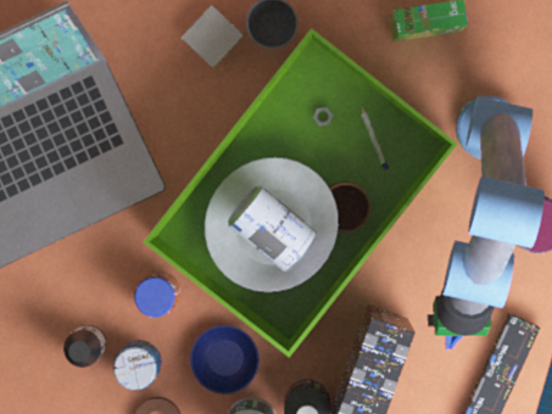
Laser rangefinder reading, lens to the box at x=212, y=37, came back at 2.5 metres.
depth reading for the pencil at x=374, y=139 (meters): 2.5
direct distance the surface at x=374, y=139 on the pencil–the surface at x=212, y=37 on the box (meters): 0.2
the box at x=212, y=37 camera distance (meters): 2.5
